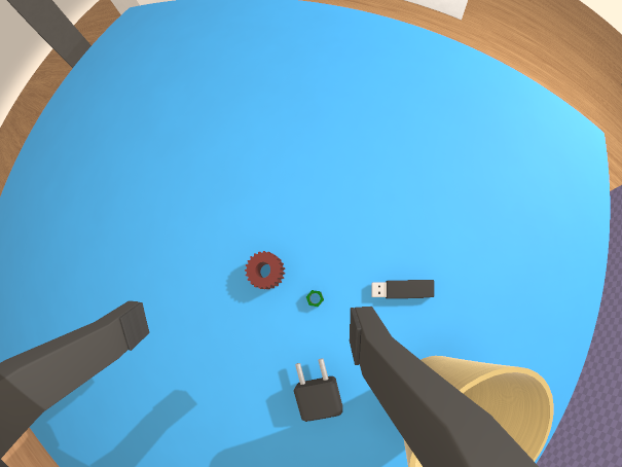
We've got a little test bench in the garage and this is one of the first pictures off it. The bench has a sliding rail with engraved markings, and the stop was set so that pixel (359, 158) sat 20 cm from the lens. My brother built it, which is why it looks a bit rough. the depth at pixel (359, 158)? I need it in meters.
0.2 m.

